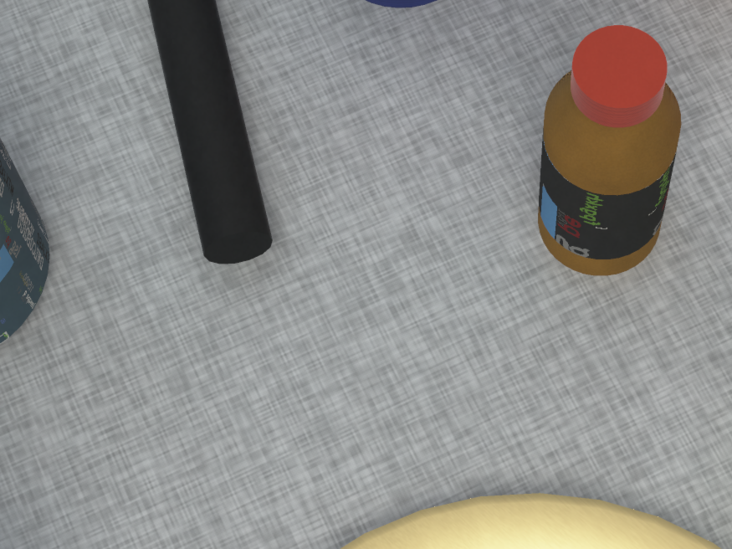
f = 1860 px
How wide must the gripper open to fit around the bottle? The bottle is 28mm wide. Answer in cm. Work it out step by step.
Real size ≈ 2.8 cm (given)
No estimate is needed, so the answer is 2.8 cm.
